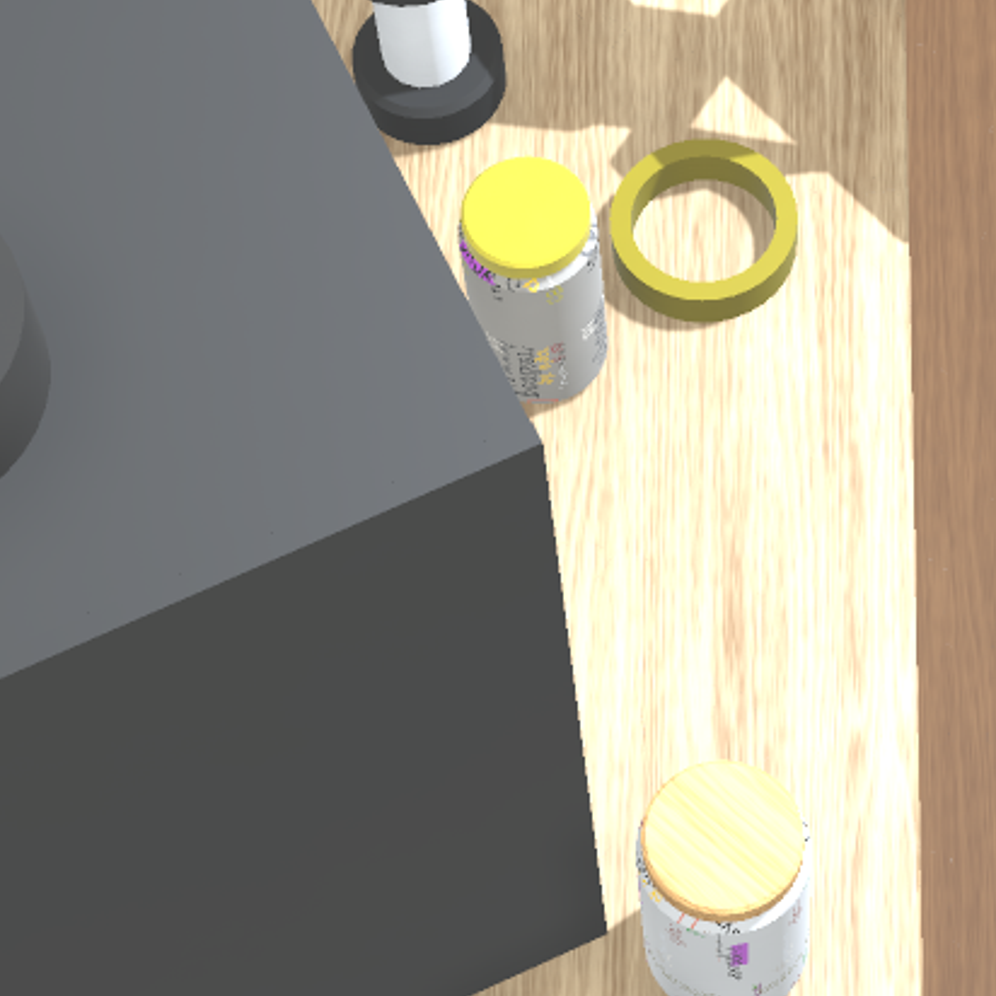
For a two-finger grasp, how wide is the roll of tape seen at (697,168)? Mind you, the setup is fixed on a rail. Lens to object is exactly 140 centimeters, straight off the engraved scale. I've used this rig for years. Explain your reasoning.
Distance: about 140.0 cm (from the question)
Edge pixels: (612, 230), (796, 230)
Size in pixels = 796 - 612 = 184 px
Focal length: about 3470 px
Actual size = distance * size in pixels / focal length = 140.0 * 184 / 3470 = 7.4 cm
